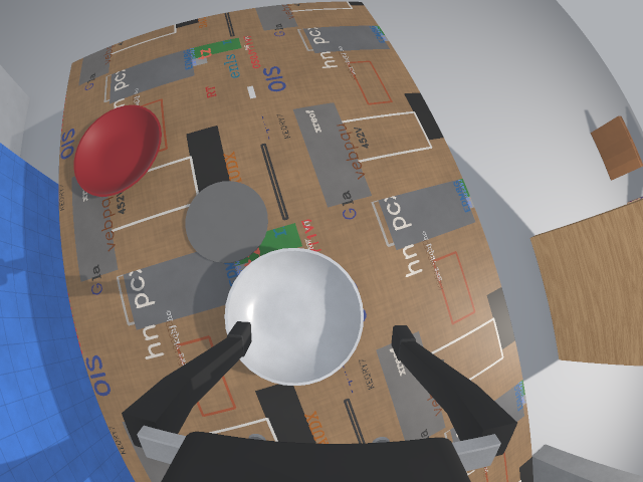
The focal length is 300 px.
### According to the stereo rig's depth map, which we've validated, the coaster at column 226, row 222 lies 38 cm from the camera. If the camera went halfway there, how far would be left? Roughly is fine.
19 cm

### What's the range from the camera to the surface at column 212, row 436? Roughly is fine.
7 cm

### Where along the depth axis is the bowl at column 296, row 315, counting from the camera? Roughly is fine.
37 cm

